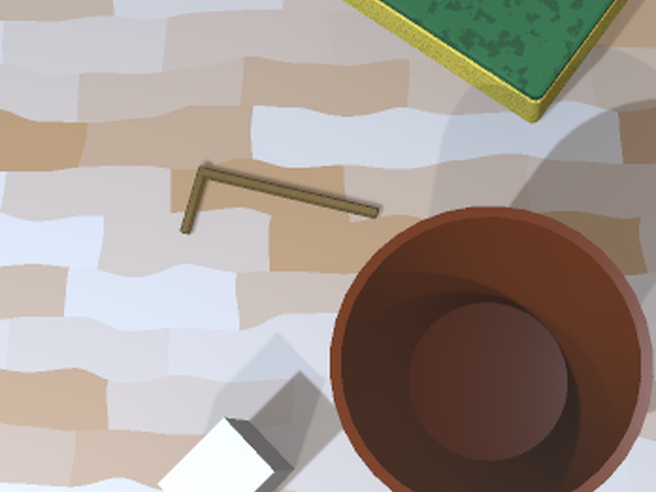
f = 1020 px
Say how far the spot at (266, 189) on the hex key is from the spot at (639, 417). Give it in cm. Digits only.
15.8
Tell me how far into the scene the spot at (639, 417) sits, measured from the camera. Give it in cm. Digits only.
25.4
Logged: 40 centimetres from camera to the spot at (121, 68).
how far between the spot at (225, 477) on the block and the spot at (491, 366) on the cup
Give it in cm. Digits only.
9.9
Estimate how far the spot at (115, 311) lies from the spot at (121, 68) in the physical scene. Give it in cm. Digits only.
9.6
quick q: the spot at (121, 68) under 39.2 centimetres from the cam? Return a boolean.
False
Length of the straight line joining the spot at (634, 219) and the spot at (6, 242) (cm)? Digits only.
23.5
